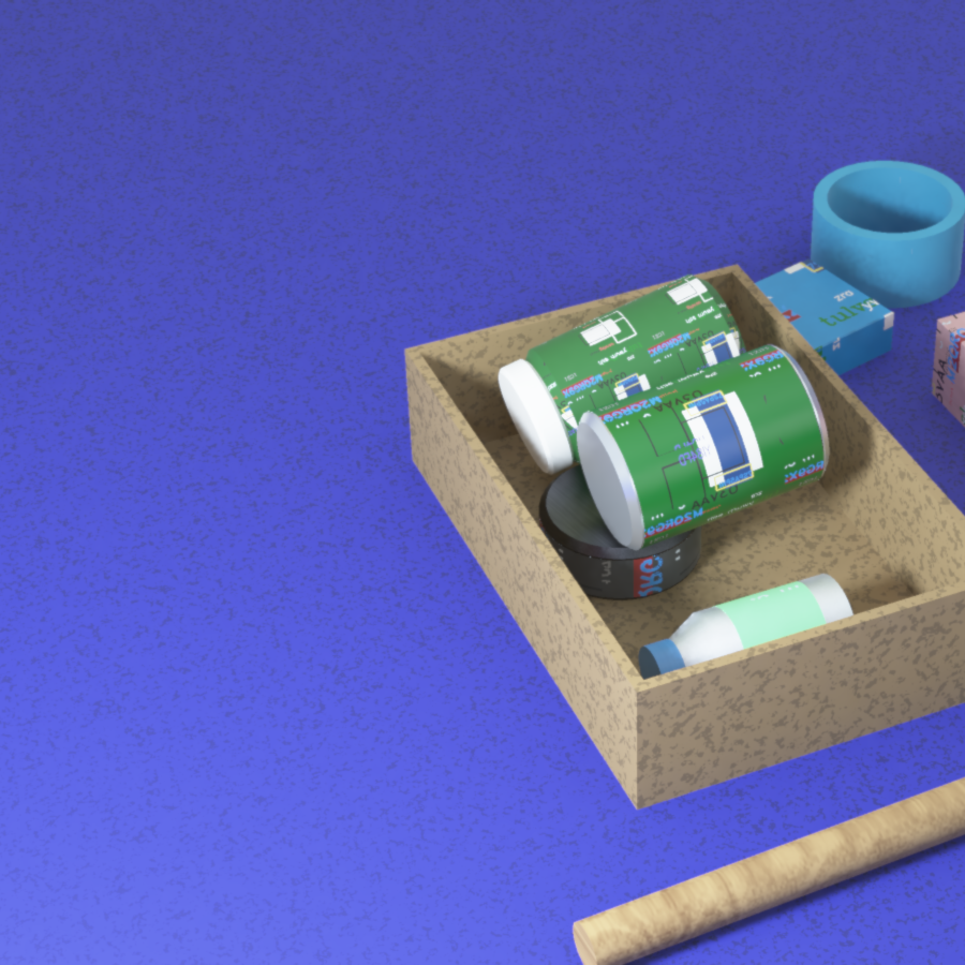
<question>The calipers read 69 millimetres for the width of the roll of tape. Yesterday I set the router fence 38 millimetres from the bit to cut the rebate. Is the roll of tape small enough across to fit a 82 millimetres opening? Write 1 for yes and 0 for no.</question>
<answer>1</answer>
